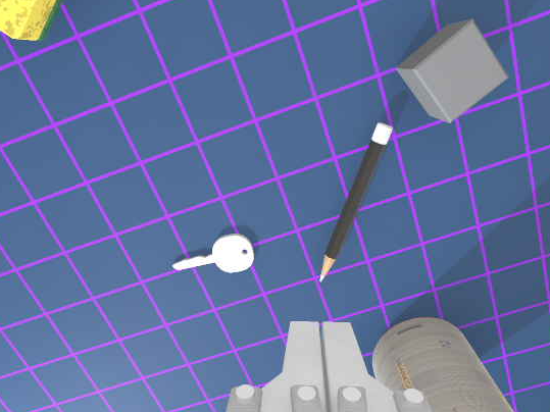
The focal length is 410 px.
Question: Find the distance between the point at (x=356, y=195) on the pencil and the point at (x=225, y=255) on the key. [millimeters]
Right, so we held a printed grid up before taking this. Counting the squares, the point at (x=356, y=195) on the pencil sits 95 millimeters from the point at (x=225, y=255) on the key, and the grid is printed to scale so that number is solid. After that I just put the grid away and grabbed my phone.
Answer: 95

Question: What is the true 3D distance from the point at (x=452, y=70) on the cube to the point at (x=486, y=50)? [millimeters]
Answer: 18

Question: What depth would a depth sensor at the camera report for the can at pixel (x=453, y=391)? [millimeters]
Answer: 220

